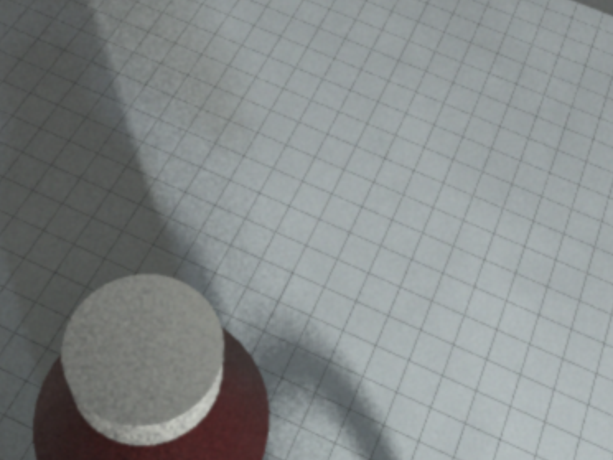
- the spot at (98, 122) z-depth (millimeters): 359
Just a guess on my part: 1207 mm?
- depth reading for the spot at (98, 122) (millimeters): 359
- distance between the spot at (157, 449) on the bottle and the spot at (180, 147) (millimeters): 204
